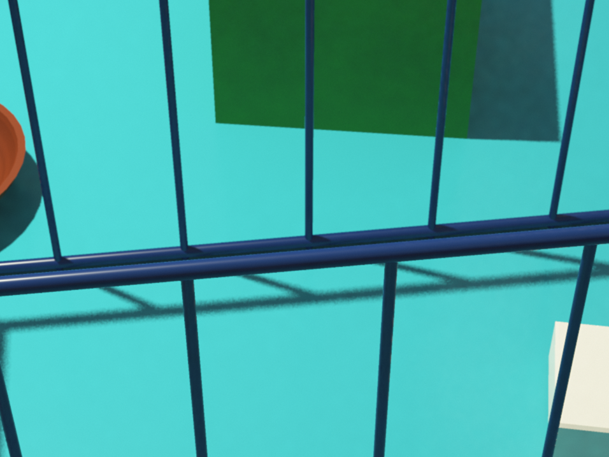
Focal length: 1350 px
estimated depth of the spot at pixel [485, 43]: 61 centimeters
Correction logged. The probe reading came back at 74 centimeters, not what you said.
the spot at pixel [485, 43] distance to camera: 74 centimeters
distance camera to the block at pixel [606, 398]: 53 centimeters
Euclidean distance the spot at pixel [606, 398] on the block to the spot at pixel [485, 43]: 27 centimeters
